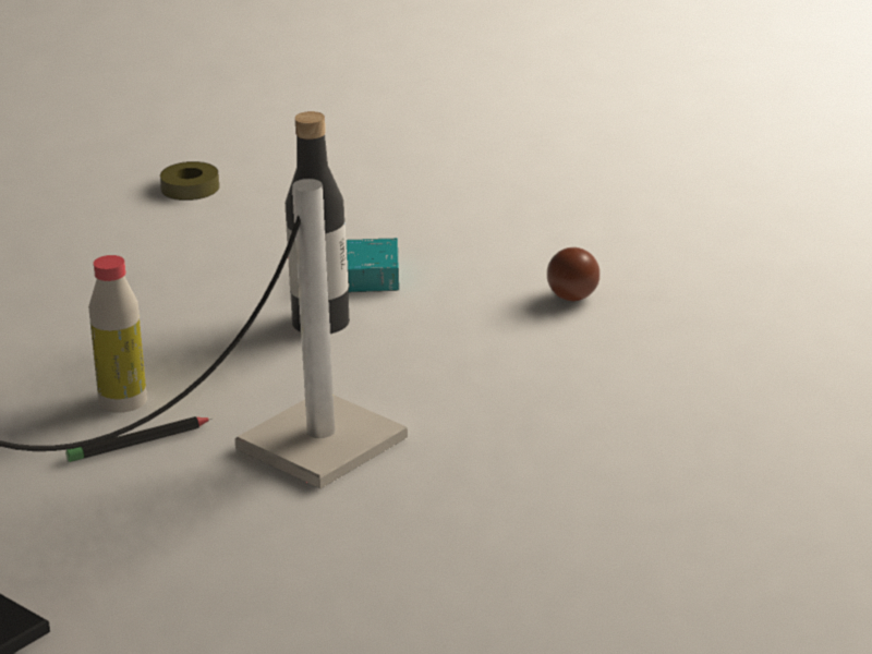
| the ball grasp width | 0.06 metres |
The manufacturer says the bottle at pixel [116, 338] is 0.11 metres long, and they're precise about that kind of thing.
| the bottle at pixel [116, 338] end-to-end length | 0.11 metres |
